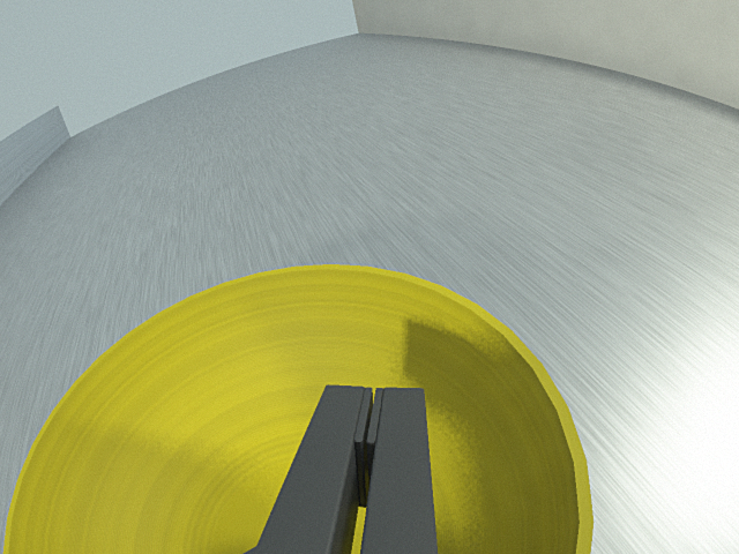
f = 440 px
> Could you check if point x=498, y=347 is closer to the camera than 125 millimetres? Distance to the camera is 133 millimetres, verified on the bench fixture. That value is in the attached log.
no
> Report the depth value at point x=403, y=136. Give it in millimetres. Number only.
466
